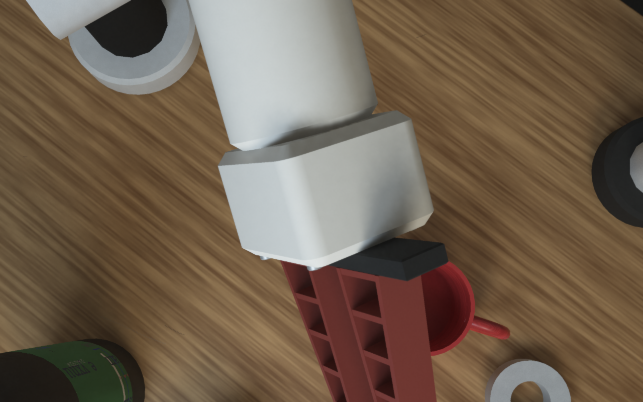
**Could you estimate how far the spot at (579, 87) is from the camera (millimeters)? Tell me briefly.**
617 millimetres.

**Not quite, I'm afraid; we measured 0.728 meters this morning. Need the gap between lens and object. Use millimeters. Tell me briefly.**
Using the given value, 728 millimetres.

